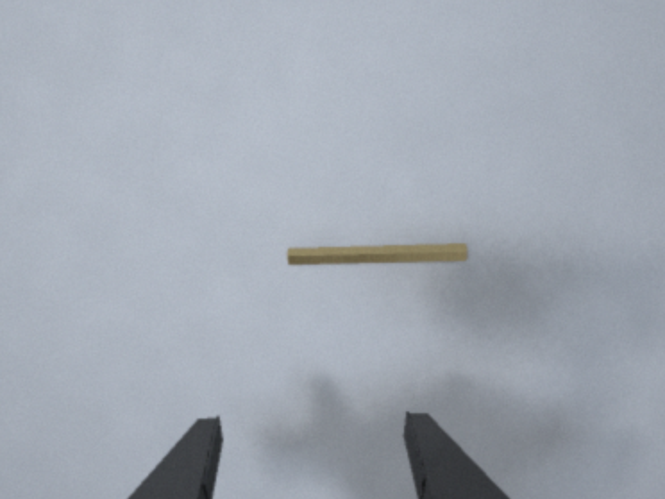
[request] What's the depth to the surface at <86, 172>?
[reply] 16.8 centimetres or so.
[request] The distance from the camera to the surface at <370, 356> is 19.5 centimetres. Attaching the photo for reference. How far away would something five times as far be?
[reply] That would be 97.5 centimetres.
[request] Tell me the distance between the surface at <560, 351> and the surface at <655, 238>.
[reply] 5.2 centimetres
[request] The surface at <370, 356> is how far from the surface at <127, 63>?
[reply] Straight line: 13.6 centimetres.
